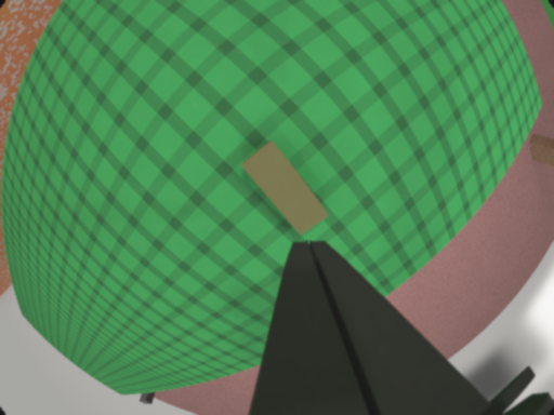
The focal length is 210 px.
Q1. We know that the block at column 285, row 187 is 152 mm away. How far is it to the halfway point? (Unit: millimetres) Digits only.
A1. 76

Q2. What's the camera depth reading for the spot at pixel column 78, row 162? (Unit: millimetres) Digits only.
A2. 147

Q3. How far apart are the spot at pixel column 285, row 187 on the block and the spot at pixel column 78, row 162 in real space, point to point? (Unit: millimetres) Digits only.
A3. 213

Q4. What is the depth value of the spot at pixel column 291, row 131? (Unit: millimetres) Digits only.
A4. 150

